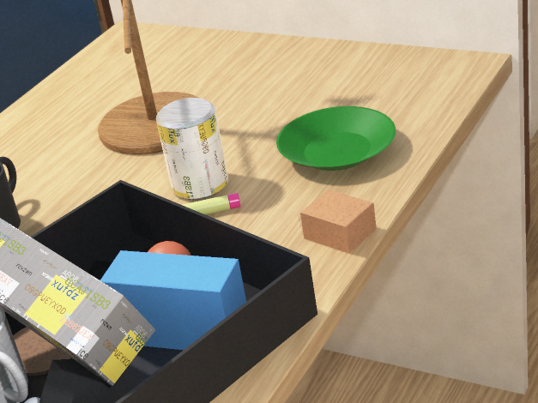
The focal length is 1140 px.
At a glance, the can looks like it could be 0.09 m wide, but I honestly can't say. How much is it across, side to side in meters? roughly 0.07 m
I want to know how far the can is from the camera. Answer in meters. roughly 1.39 m
